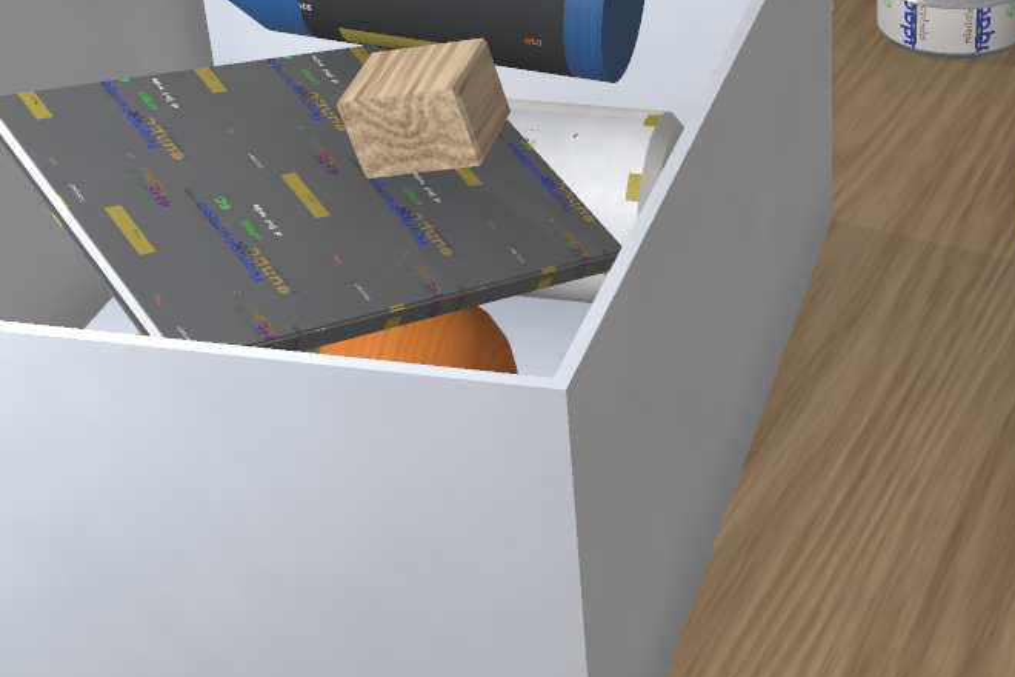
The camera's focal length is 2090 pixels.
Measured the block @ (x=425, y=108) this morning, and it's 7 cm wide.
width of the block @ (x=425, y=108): 7 cm
